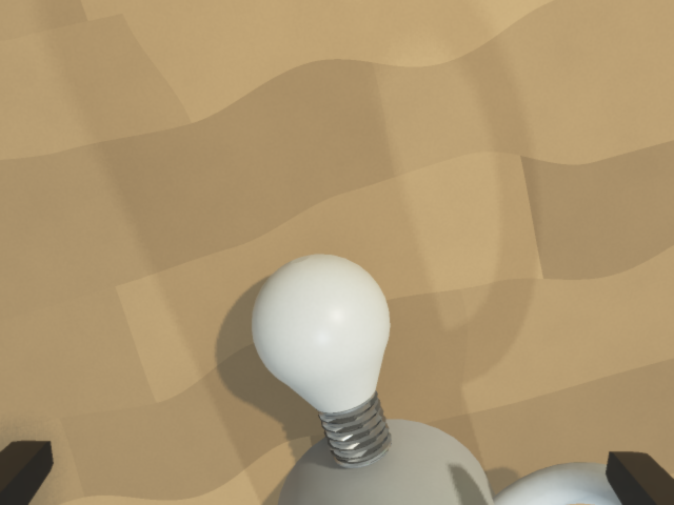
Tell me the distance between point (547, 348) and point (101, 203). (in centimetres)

13.2 centimeters.

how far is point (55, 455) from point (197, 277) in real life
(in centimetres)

7 centimeters.

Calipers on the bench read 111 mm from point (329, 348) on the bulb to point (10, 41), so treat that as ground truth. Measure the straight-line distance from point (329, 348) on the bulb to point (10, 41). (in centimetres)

11.1 centimeters.

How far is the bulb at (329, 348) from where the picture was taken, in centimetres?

13.3 centimeters.

